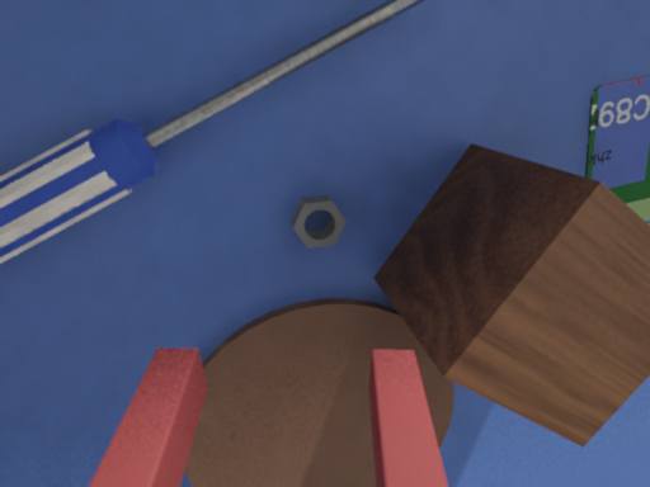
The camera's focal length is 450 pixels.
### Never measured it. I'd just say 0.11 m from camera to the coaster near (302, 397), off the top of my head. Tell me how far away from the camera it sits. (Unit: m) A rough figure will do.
0.14 m.

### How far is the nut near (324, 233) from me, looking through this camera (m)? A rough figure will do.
0.13 m.

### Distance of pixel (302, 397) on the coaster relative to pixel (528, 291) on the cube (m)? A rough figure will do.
0.08 m.

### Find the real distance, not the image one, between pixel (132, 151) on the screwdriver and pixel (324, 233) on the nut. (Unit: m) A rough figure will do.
0.05 m.

